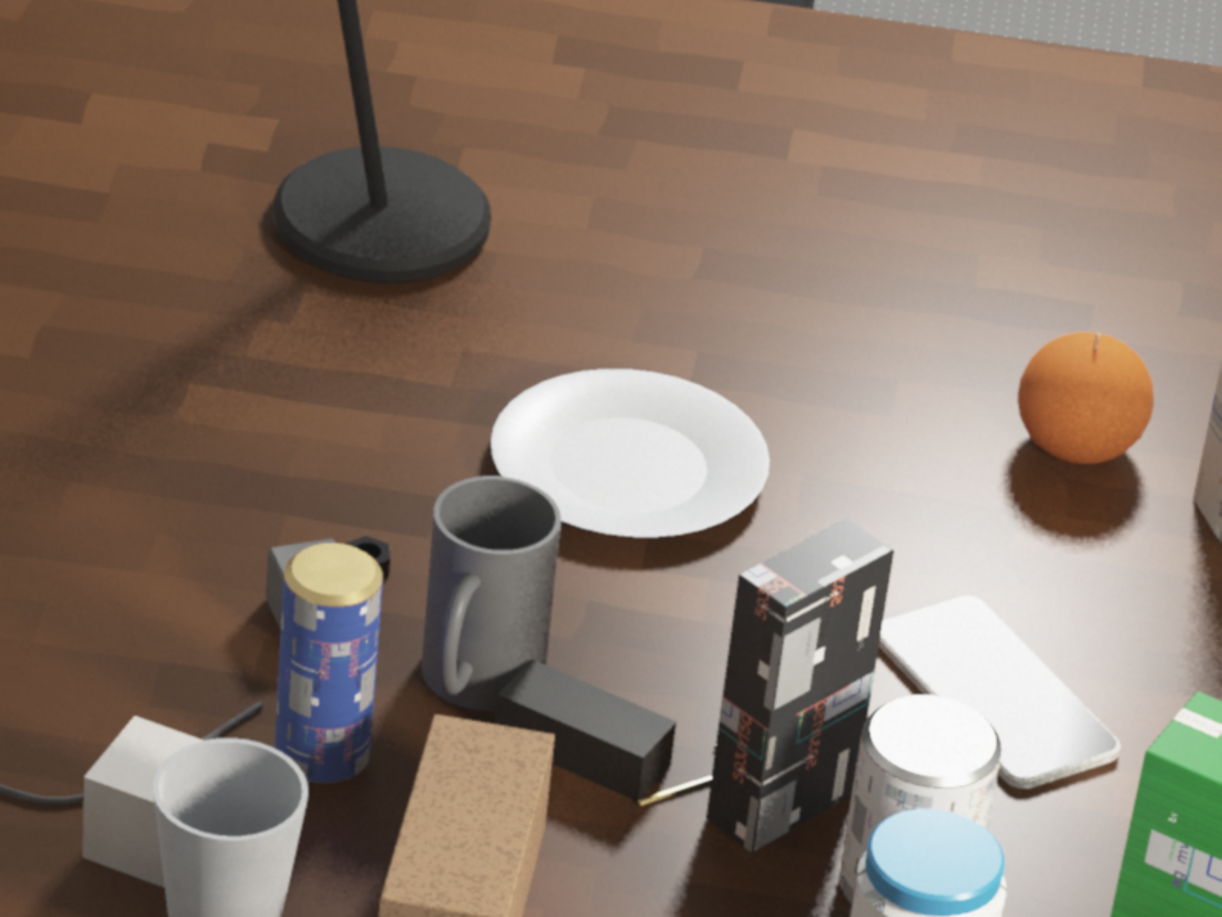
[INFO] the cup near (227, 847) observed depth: 7.8 feet
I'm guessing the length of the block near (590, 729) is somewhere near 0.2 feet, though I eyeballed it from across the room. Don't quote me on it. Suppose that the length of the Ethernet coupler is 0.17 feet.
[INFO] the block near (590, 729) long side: 0.3 feet
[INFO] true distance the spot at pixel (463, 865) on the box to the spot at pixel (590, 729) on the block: 0.6 feet
